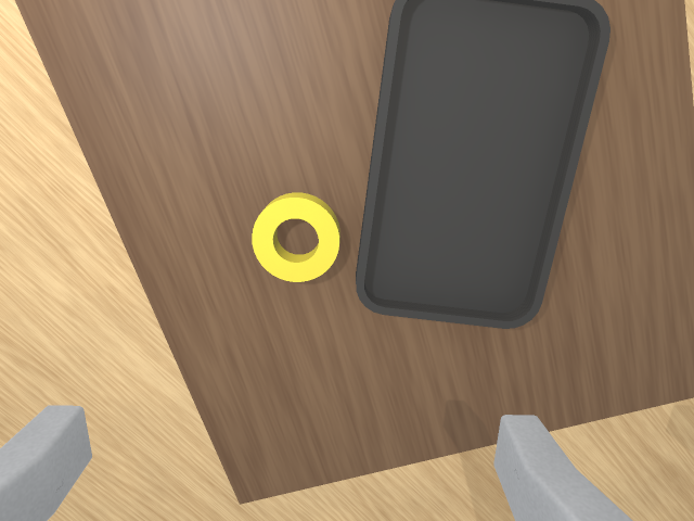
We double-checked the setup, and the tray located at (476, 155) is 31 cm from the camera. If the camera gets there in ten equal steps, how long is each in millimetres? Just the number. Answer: 31
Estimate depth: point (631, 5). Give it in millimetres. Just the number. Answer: 286
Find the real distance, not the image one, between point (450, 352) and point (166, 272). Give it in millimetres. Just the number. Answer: 203
